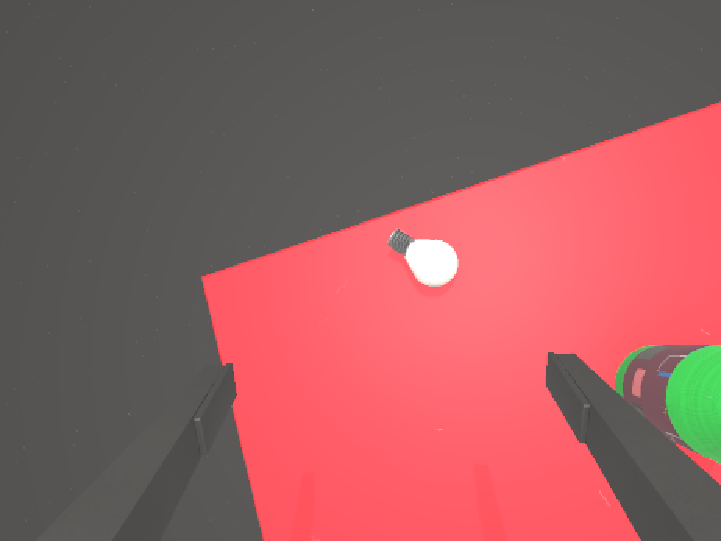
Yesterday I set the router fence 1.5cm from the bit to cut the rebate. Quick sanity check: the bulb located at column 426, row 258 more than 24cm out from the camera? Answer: yes
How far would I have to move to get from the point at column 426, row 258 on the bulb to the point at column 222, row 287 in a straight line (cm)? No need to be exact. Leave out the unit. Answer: 14
